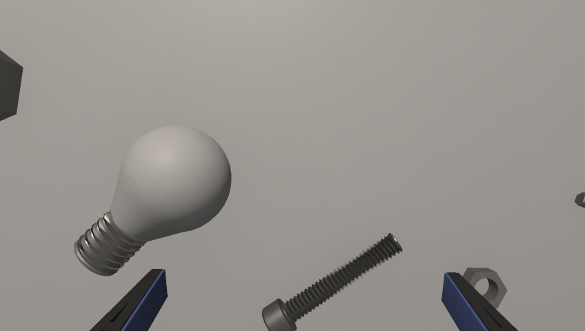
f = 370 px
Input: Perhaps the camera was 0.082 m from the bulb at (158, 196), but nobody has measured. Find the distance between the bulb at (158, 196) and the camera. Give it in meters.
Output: 0.108 m.
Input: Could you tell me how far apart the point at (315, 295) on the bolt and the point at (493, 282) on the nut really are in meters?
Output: 0.064 m.
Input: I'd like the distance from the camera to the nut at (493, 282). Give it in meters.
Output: 0.134 m.
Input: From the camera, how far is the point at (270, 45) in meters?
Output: 0.144 m.
